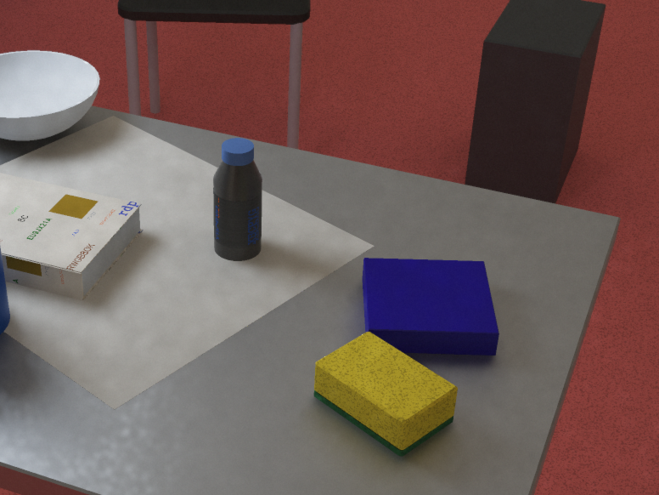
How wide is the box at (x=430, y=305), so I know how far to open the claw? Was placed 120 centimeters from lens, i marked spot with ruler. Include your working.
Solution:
Distance = 120.0 cm, as given
Edge pixels: (363, 304), (493, 308)
Size in the image = √((493 − 363)² + (308 − 304)²) = 130 px
Focal length ≈ 1190 px
Actual size = distance × size in the image ÷ focal length = 120.0 × 130 ÷ 1190 = 13.1 cm
